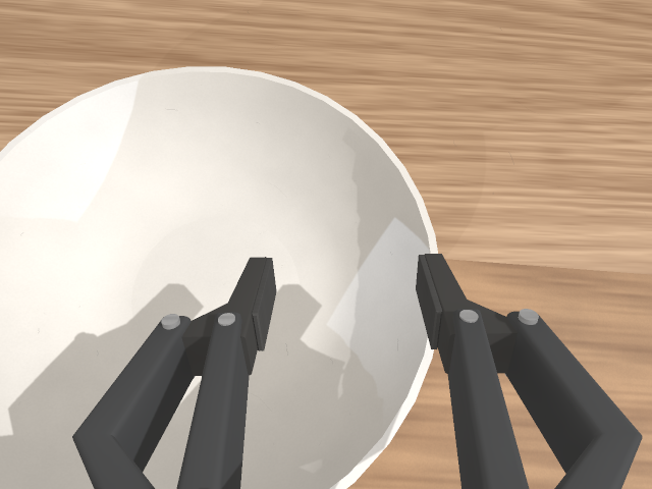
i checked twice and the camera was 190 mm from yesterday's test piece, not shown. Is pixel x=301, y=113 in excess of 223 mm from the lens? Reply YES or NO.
NO
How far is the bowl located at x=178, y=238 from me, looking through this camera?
Measured from the camera, the bowl located at x=178, y=238 is 200 mm away.
